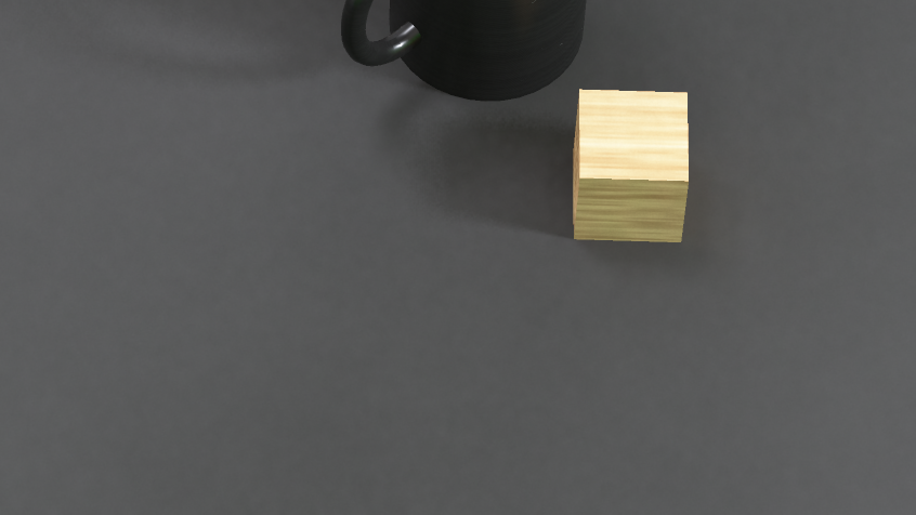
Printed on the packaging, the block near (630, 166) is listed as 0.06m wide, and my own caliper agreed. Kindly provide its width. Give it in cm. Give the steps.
Physical size ~ 6.0 cm (your figure)
So the width is 6.0 cm.
